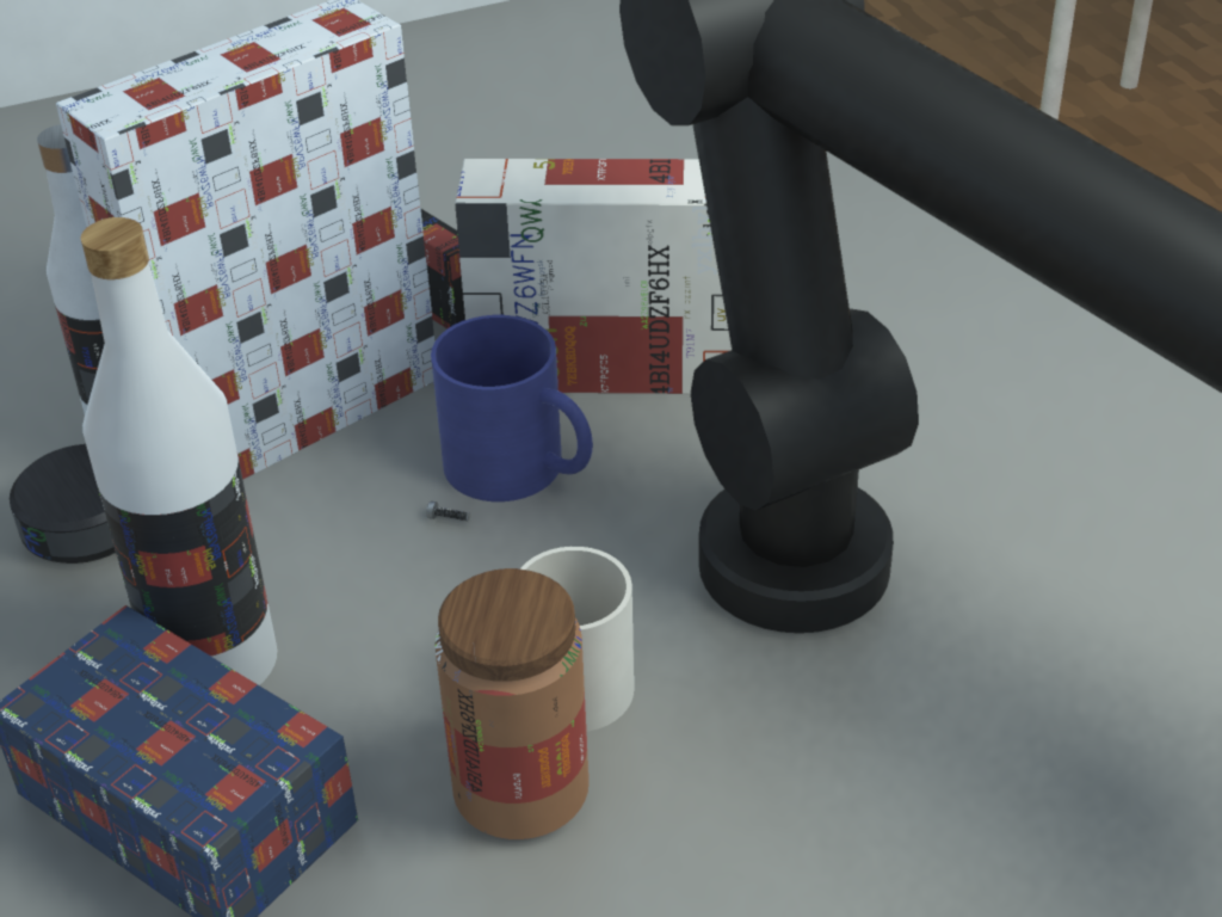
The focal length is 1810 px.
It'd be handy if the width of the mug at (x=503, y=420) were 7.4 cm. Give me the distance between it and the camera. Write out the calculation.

Real size: about 9.0 cm
Opposite edges: (438, 414), (572, 400)
Apparent size = sqrt((572 - 438)^2 + (414 - 400)^2) = 135 px
Distance from the camera = focal length * real size / apparent size = 1810 * 9.0 / 135 = 120.7 cm
